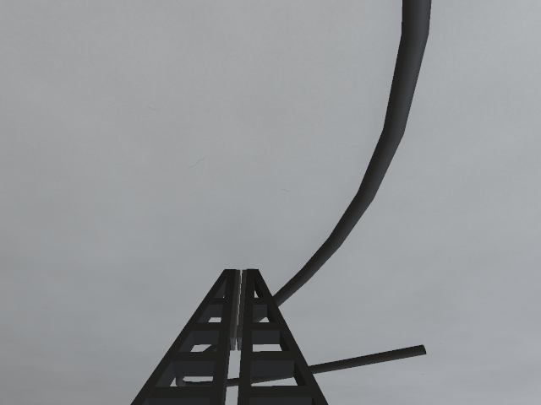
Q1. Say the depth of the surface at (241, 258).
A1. Approximately 14.5cm.

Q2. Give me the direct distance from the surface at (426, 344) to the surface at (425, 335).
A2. Approximately 1.4cm.

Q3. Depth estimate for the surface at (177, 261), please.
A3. Approximately 14.8cm.

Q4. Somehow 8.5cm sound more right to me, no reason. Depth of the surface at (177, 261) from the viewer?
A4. Approximately 14.8cm.

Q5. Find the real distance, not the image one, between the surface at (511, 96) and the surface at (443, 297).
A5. Approximately 10.5cm.

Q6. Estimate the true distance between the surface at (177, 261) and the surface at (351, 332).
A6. Approximately 10.7cm.

